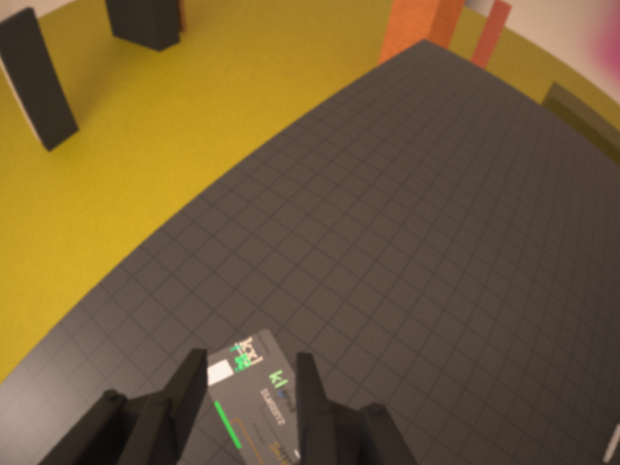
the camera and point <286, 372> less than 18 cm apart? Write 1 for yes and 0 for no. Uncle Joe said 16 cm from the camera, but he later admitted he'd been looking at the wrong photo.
0
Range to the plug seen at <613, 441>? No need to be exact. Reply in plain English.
Depth: 19 cm.
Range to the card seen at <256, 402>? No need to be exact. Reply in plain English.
Roughly 20 cm from the viewpoint.
